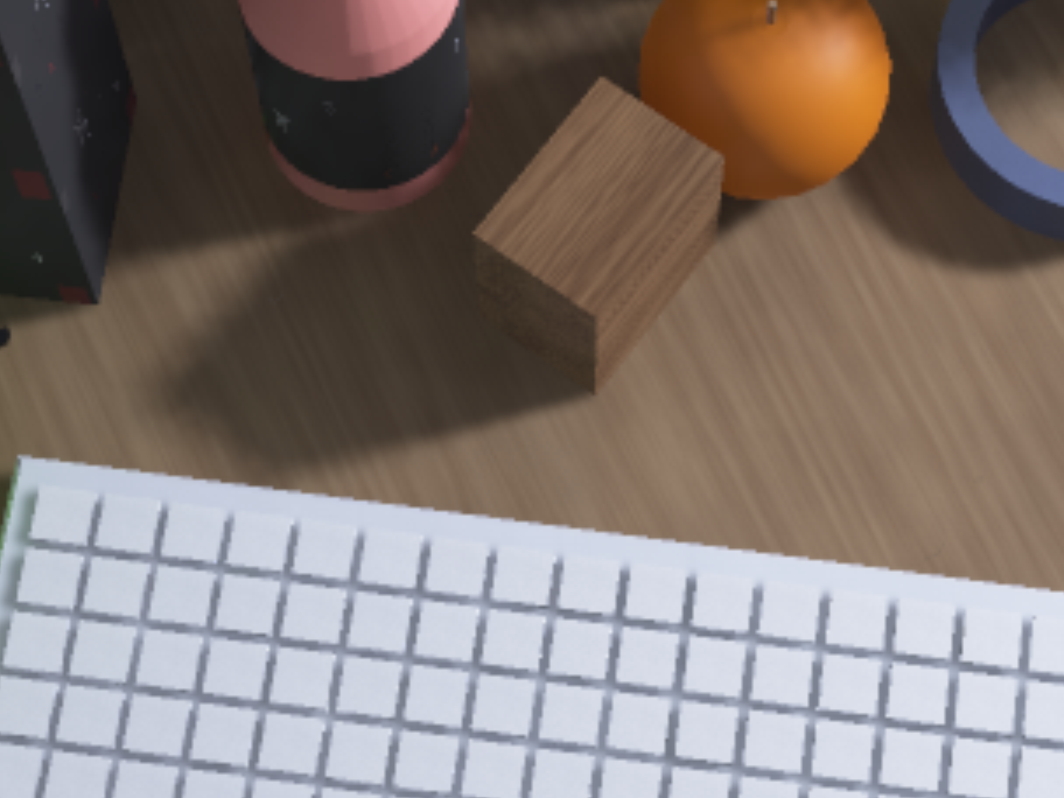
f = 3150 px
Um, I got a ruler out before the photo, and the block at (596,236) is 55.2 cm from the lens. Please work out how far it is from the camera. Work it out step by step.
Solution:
Depth = 55.2 cm (your figure)
So the depth is 55.2 cm.
